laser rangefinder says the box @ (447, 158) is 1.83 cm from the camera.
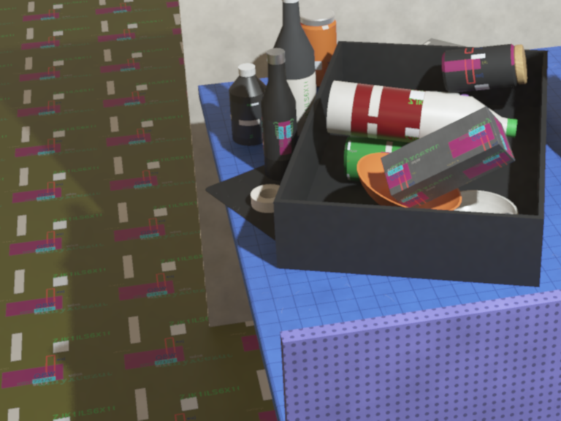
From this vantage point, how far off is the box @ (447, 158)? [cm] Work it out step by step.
1.83 cm can't be right, so I'll go by the picture.
Physical size ~ 9.3 cm
Edge pixels: (433, 131), (459, 186)
Size in pixels = sqrt((459 - 433)**2 + (186 - 131)**2) = 61 px
Focal length ~ 1200 px
Depth = focal length * physical size / size in pixels = 1200 * 9.3 / 61 = 183.0 cm
